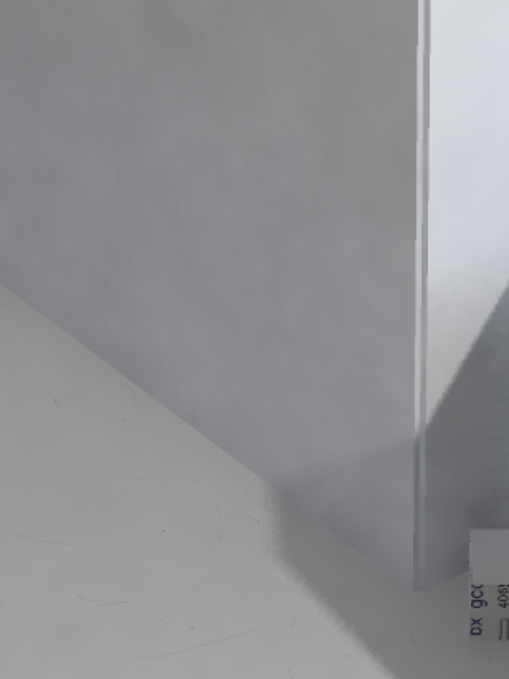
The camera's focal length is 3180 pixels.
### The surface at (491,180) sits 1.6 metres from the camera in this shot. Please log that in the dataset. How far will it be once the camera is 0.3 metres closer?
1.3 metres

